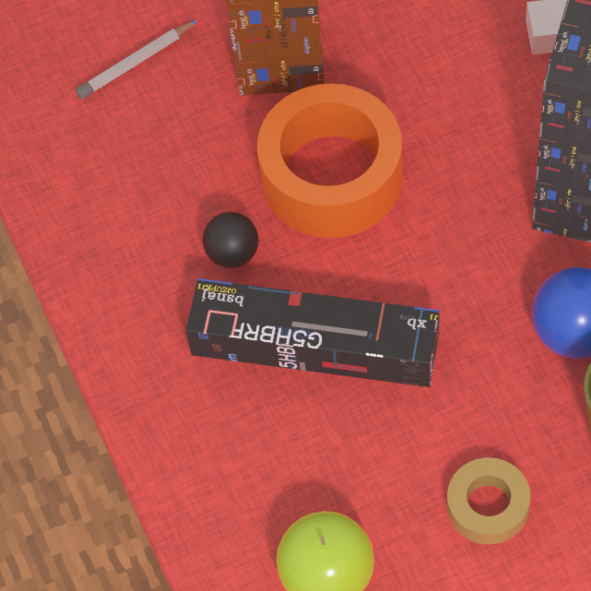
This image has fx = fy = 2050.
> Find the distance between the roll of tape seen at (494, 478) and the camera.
4.9 ft
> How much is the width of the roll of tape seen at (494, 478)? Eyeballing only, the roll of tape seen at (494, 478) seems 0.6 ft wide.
0.2 ft
